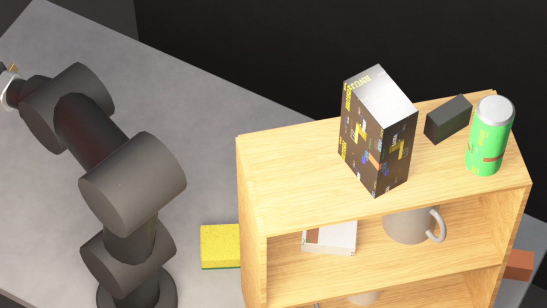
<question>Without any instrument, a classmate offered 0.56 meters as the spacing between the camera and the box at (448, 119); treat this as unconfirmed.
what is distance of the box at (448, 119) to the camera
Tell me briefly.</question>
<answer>About 1.82 meters.</answer>
